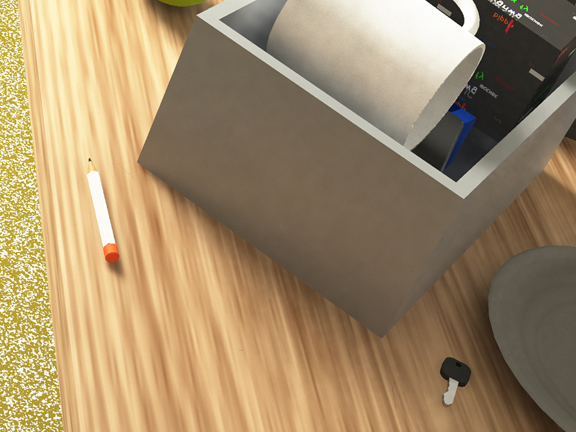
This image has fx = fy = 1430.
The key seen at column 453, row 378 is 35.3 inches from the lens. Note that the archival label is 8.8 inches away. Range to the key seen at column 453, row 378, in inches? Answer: 35.3 inches
